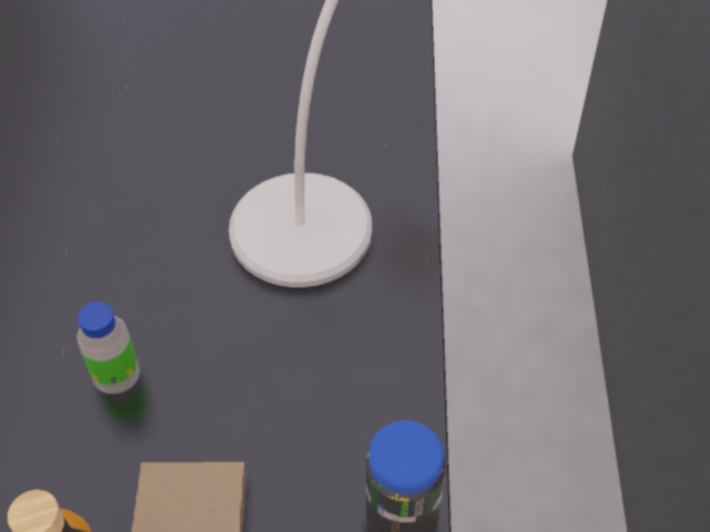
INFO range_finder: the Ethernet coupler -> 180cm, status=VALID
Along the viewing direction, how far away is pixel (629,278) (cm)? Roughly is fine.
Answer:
170cm
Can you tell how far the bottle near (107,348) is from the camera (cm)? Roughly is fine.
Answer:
89cm
